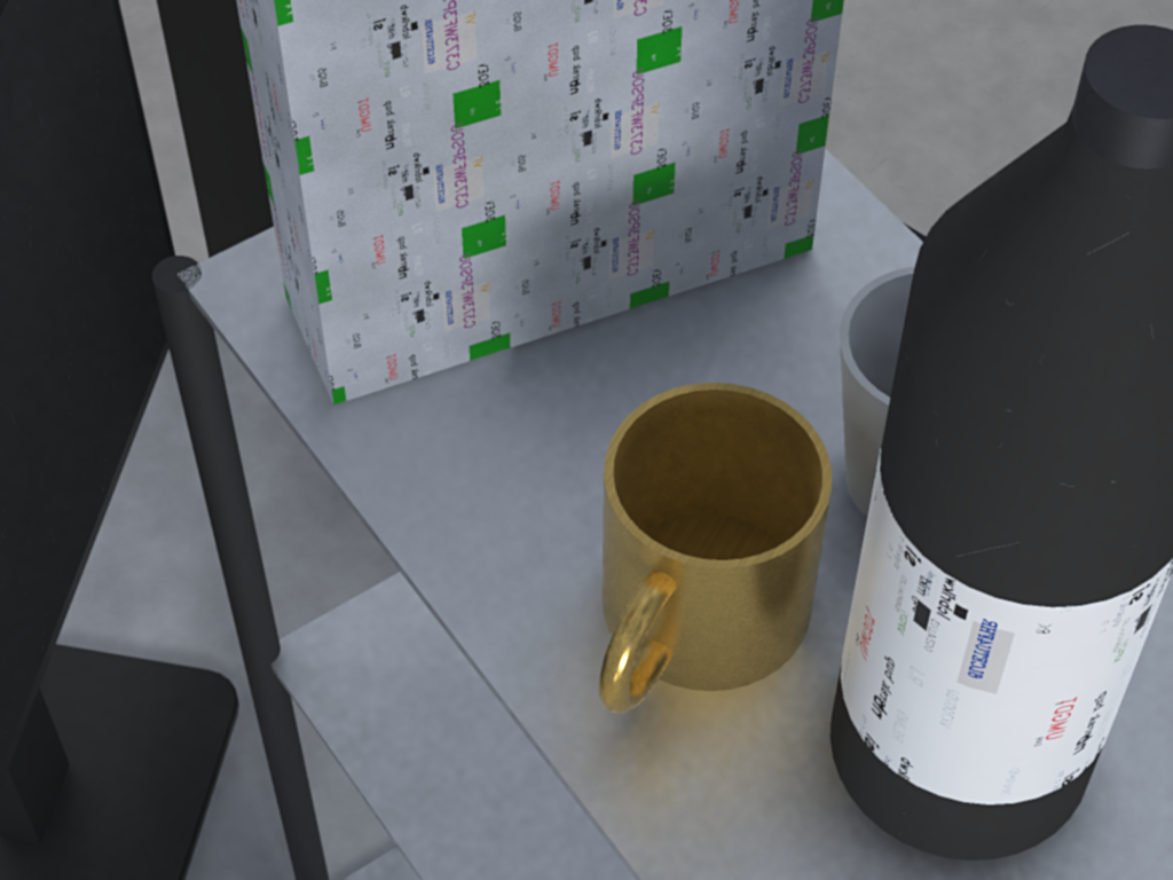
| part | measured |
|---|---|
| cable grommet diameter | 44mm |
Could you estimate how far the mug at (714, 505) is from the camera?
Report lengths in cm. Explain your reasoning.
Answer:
Real size ~ 10.5 cm
Opposite edges: (712, 690), (720, 383)
Size in the image = sqrt((720 - 712)**2 + (690 - 383)**2) = 307 px
Focal length ~ 2220 px
Distance from the camera = focal length * real size / size in the image = 2220 * 10.5 / 307 = 75.9 cm
